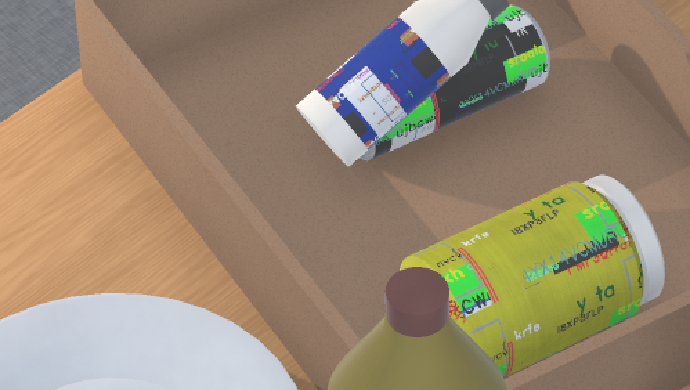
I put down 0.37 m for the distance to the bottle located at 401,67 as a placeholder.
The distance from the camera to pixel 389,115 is 1.95 m.
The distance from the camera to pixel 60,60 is 2.95 m.
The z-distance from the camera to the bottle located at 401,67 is 1.94 m.
